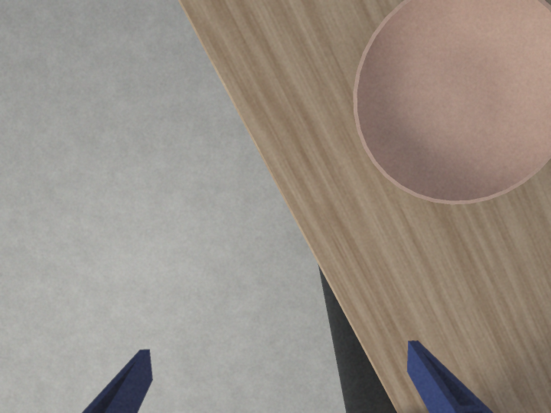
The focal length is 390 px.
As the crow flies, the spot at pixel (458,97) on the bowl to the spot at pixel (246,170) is 934 mm.
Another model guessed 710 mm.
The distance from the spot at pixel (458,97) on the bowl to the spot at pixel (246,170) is 934 mm.
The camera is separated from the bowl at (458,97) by 329 mm.
